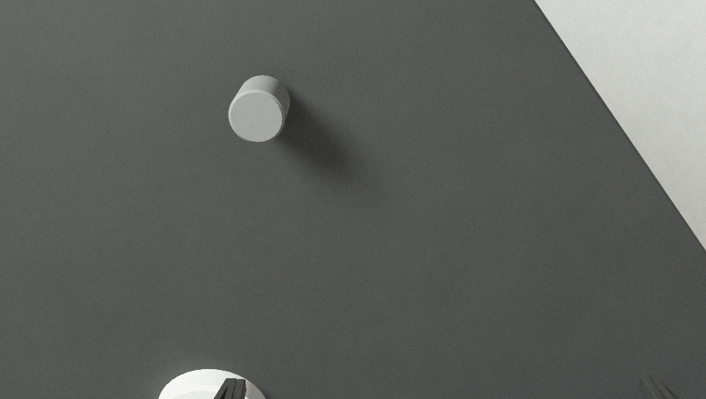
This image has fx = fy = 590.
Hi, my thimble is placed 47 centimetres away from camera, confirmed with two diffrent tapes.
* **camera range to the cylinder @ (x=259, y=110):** 33.1 centimetres
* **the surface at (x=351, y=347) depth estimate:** 44.8 centimetres
